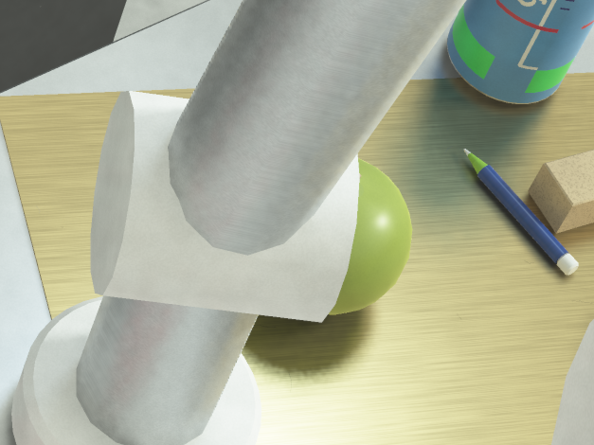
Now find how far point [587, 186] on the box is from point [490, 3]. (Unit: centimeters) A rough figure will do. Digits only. 11
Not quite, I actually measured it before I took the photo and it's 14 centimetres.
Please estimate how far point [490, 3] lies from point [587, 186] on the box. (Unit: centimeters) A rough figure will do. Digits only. 14
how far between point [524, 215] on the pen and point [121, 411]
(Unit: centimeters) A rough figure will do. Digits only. 38
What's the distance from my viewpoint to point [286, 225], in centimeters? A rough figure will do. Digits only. 123
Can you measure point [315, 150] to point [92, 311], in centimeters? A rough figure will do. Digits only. 35
